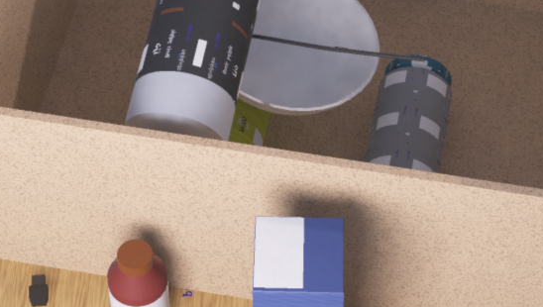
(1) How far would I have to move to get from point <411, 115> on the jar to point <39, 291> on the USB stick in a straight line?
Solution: 38 cm.
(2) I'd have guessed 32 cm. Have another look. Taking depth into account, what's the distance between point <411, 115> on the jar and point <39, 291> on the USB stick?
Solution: 38 cm.
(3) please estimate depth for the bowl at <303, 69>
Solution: 162 cm.
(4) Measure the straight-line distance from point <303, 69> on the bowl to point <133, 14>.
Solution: 23 cm.
